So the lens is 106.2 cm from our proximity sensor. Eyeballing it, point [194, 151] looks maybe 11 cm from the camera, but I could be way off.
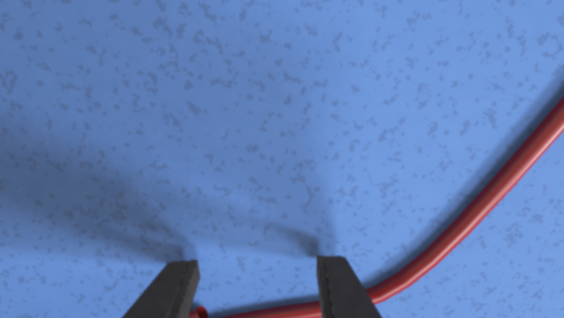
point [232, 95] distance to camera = 8.2 cm.
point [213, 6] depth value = 7.4 cm.
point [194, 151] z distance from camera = 8.8 cm.
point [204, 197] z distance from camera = 9.4 cm.
